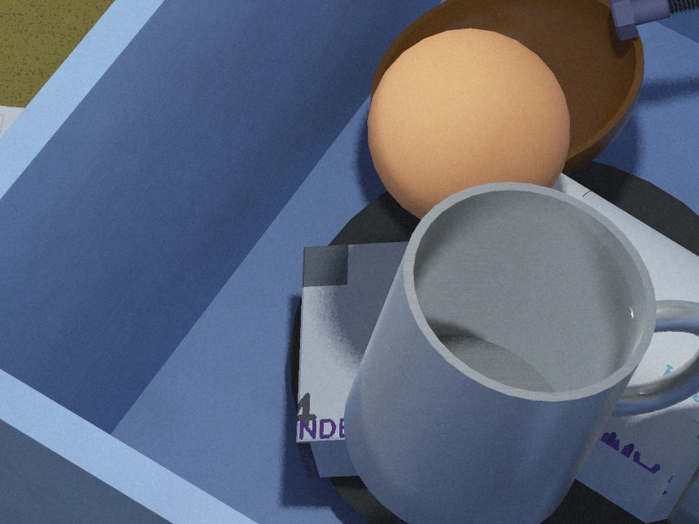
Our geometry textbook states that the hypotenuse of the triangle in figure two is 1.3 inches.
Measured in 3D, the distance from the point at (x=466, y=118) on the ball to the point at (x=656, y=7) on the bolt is 6.9 inches.
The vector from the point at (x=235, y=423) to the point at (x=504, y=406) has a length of 9.9 inches.
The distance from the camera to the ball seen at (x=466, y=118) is 33.6 inches.
